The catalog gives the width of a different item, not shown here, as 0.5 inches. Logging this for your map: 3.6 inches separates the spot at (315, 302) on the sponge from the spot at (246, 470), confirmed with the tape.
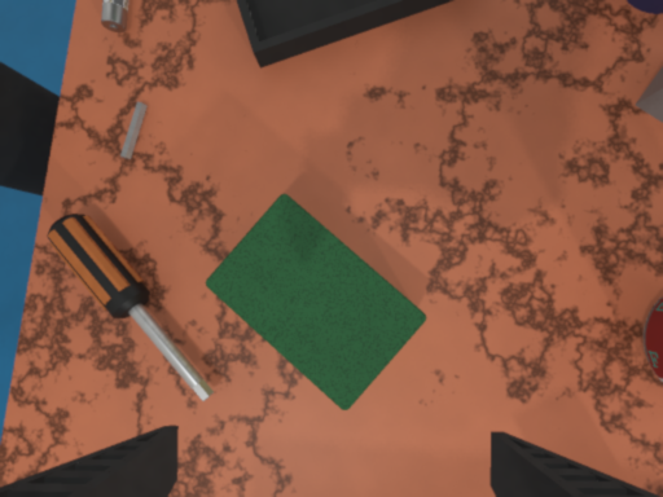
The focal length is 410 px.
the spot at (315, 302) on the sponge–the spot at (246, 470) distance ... 3.6 inches.
